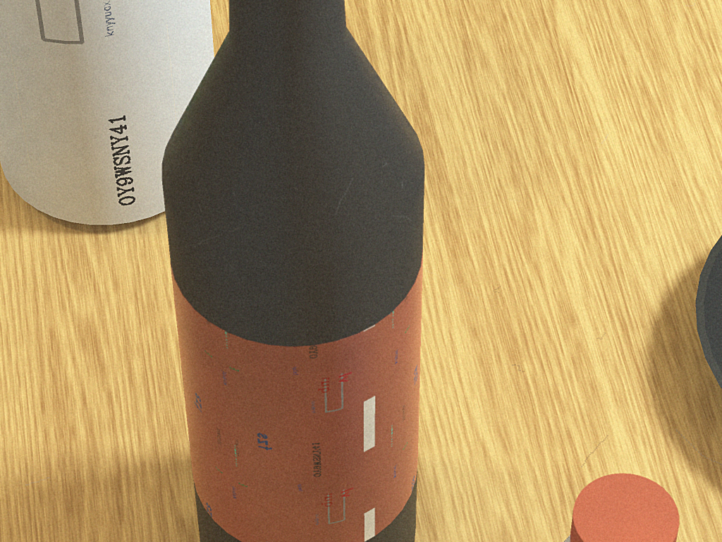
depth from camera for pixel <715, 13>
About 95.8 cm.
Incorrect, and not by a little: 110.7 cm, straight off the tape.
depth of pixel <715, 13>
110.7 cm.
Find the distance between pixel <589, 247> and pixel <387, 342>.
About 25.9 cm.
